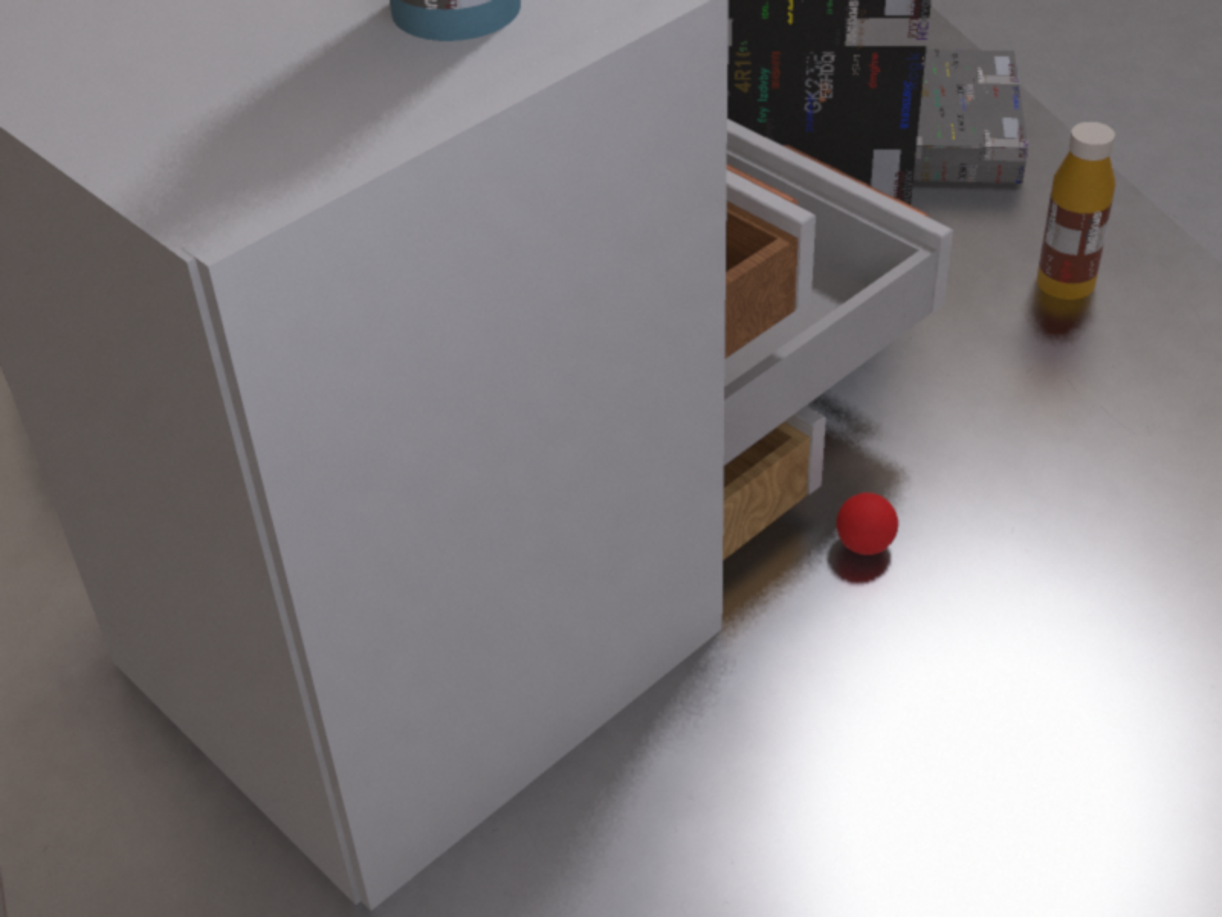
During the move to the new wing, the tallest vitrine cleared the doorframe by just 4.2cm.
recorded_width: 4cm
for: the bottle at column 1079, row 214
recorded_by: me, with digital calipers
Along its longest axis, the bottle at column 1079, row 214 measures 13cm.
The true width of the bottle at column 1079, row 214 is 4cm.
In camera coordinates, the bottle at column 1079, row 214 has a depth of 112cm.
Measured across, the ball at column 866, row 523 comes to 4cm.
